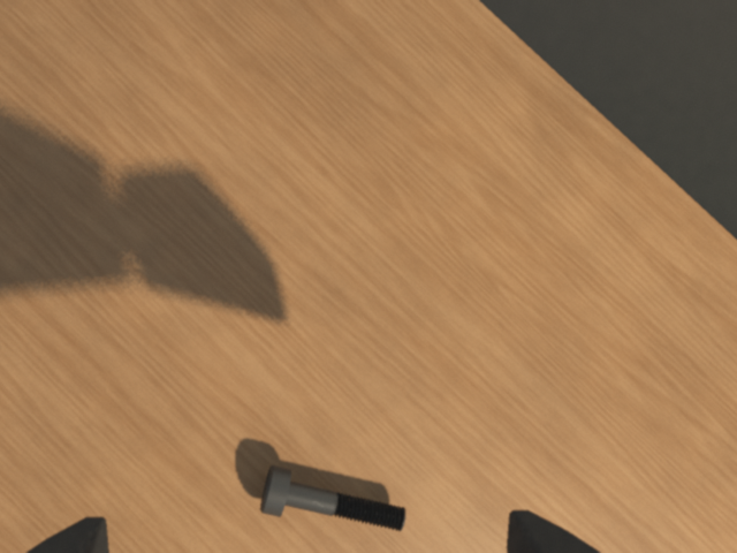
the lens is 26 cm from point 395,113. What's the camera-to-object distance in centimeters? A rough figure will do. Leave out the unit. 26
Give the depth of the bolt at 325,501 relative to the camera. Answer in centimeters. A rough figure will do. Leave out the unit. 21
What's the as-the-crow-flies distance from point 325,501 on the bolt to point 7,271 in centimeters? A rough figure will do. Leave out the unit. 13
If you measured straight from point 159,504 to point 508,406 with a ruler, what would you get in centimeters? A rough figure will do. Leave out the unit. 12
